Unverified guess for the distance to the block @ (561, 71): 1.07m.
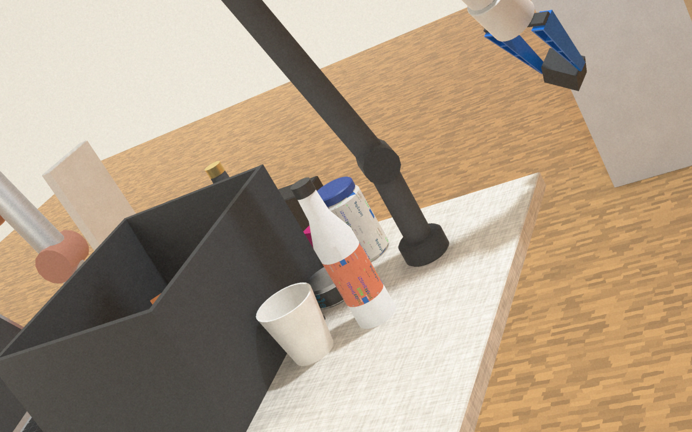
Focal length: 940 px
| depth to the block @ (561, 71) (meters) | 1.37 |
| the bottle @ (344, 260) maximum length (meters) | 0.24 |
